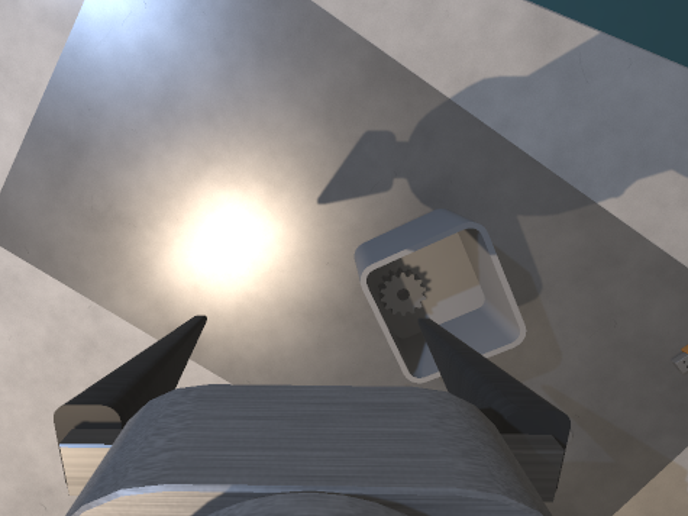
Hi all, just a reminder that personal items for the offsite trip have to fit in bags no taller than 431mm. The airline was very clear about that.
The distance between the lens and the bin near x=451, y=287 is 310mm.
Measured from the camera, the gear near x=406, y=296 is 302mm away.
